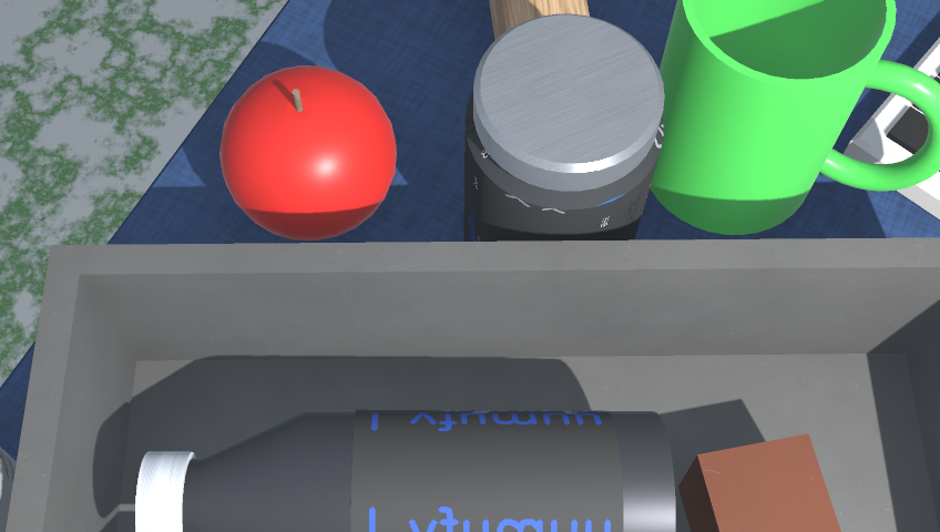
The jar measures 6.2 cm across.
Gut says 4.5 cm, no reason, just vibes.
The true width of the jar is 6.2 cm.
